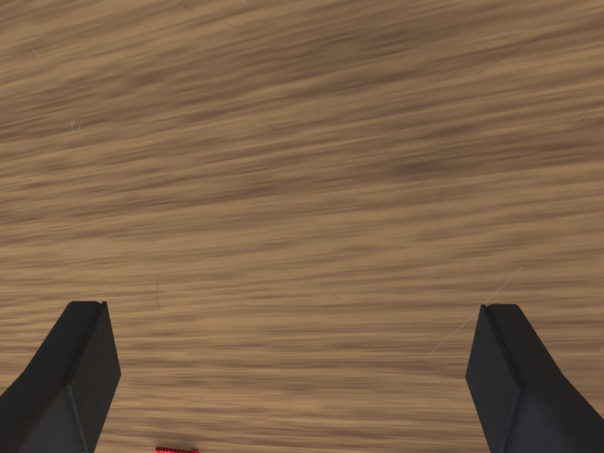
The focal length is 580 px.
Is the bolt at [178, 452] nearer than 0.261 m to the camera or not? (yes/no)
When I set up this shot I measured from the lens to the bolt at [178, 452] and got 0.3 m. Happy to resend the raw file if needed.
No.
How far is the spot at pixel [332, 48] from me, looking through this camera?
0.173 m.
